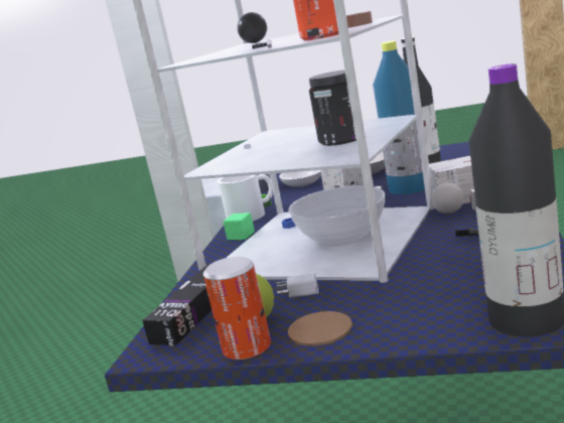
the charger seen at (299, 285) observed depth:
39 inches
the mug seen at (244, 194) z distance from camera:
54.8 inches
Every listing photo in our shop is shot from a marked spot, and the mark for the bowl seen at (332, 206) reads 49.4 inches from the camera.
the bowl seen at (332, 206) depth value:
49.4 inches
